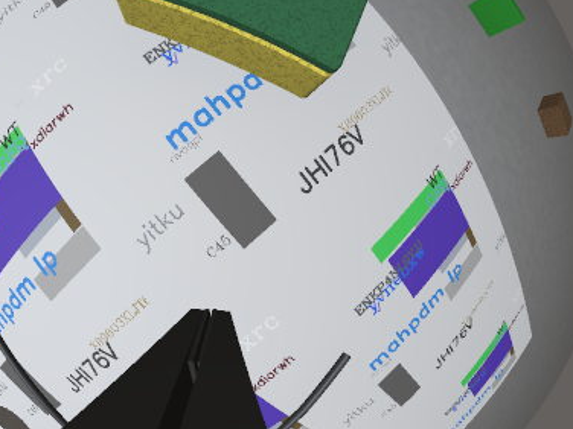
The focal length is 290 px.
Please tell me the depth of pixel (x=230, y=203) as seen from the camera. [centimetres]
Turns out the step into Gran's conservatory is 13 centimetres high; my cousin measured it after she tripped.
11.5 centimetres
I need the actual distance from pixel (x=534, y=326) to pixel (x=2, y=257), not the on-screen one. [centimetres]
289.1 centimetres
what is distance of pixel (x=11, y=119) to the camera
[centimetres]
8.3 centimetres
